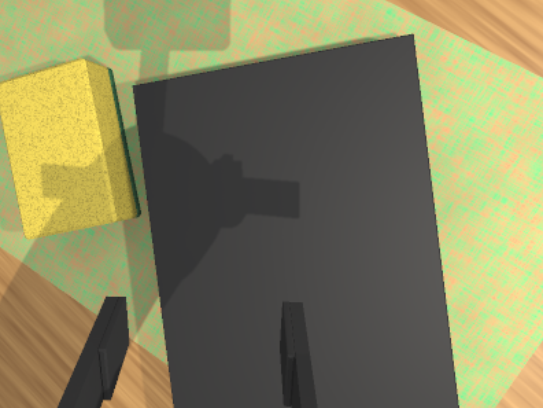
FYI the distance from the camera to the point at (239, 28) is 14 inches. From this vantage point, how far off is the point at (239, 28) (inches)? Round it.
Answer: 14 inches
